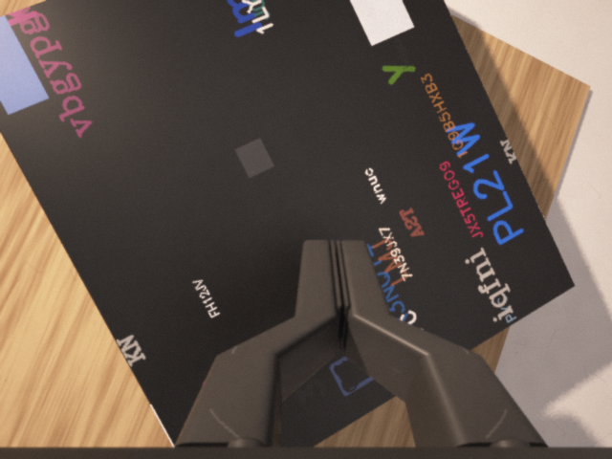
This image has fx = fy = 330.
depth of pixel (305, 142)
14.5 centimeters
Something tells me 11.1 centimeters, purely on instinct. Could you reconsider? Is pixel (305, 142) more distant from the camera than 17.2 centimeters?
nope
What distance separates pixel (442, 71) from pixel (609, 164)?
15.5 centimeters
